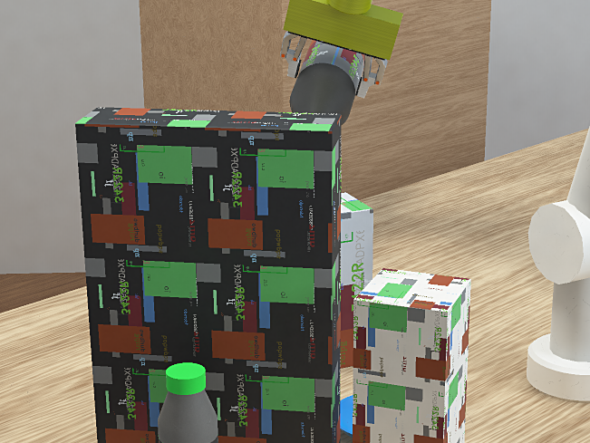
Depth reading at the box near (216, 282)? The camera is 100.2 centimeters from the box near (216, 282).
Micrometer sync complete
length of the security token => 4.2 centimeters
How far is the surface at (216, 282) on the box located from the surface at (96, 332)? Approximately 11.4 centimeters.
